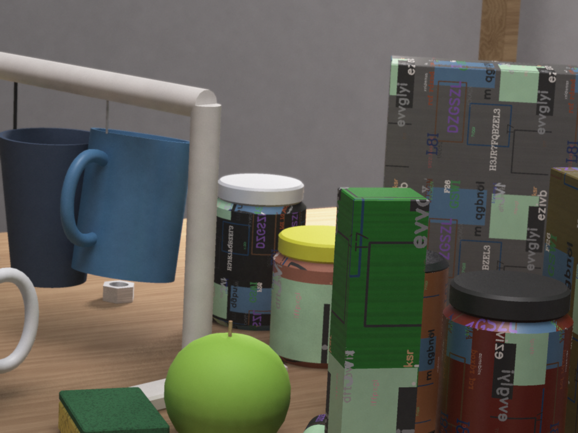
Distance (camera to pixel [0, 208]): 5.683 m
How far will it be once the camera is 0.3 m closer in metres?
5.383 m
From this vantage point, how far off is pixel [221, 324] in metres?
1.632 m
